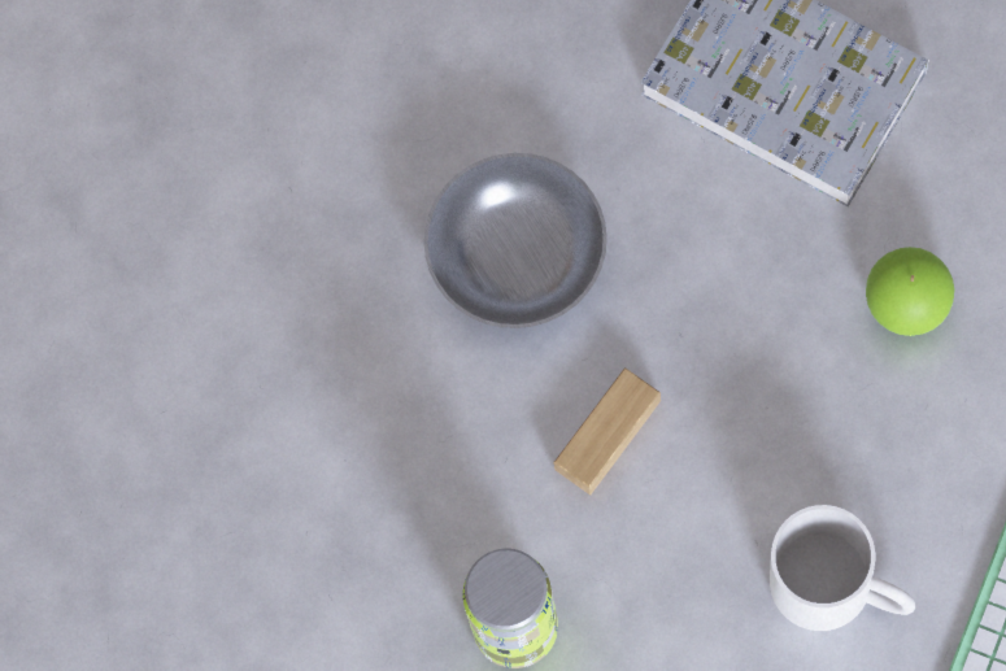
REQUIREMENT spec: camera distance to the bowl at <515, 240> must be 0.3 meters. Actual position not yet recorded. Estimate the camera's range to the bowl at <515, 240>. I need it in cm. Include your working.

Actual span ≈ 13.7 cm
Edge pixels: (425, 240), (605, 240)
Span in pixels = 605 - 425 = 180 px
Focal length ≈ 3900 px
Depth = focal length × actual span / span in pixels = 3900 × 13.7 / 180 = 296.8 cm
